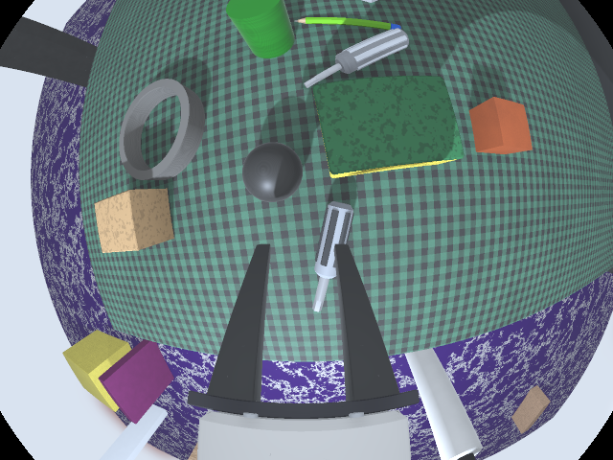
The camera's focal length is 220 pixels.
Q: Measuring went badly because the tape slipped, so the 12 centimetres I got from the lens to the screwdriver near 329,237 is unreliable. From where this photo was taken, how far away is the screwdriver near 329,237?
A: ~14.5 centimetres
